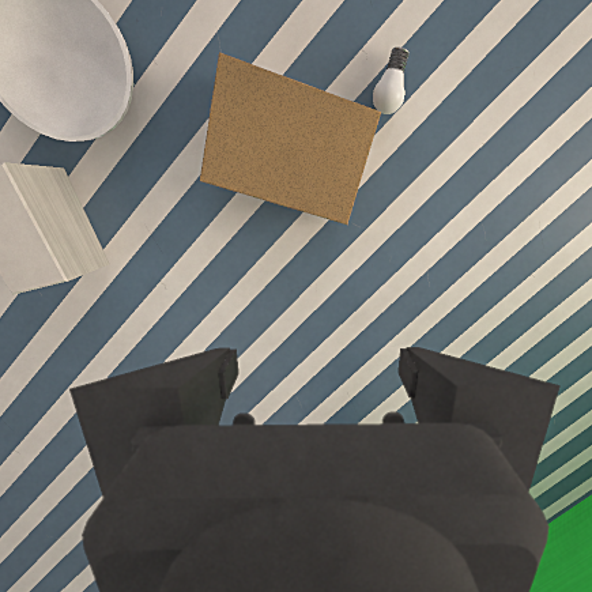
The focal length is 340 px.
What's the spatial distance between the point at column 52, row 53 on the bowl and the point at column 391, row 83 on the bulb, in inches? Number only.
9.6
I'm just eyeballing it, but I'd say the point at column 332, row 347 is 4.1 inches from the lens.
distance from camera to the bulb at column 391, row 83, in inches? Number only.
10
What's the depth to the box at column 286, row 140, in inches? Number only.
9.1
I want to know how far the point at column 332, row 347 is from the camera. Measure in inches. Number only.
13.4
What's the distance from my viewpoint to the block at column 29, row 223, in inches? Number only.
9.7
